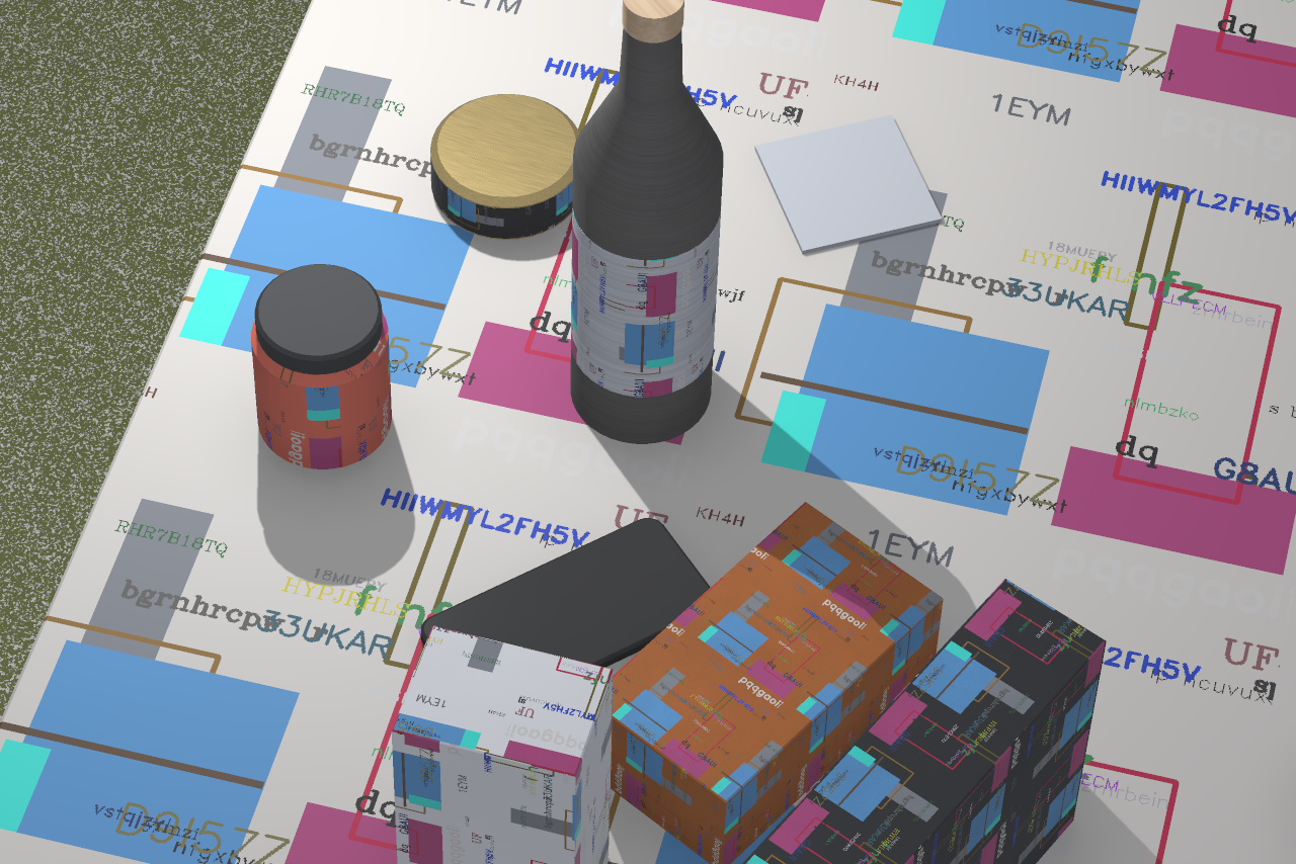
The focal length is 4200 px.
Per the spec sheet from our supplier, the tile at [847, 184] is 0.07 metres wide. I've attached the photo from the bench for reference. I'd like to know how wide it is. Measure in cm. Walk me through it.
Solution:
Physical size ≈ 7.0 cm (given)
No estimate is needed, so the answer is 7.0 cm.
